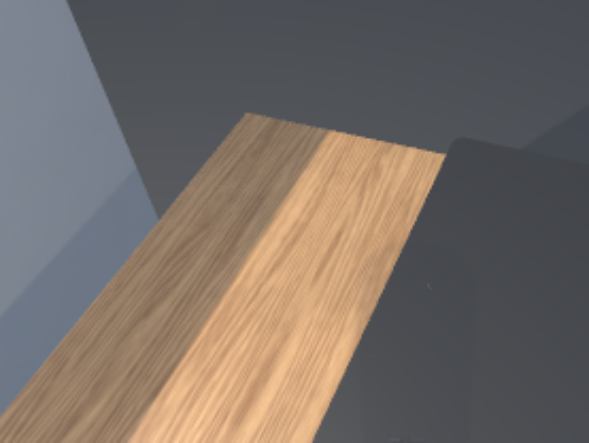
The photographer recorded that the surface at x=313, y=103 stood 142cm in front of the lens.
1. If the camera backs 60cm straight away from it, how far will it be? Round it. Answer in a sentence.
Going by the figure you gave, it's 202cm.
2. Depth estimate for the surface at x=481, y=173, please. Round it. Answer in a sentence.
That's 46cm.
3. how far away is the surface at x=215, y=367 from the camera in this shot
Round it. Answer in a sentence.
The camera is 37cm from the surface at x=215, y=367.
